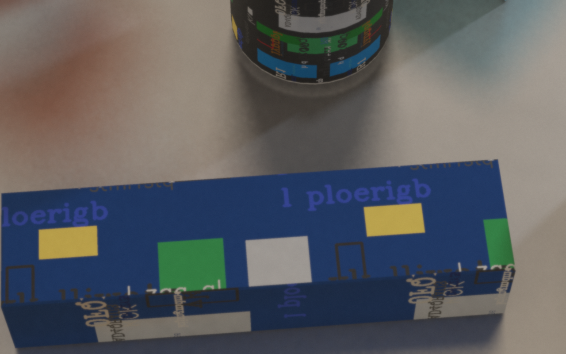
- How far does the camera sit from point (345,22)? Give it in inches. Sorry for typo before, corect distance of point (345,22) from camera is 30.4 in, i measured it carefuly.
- Depth: 30.4 in.
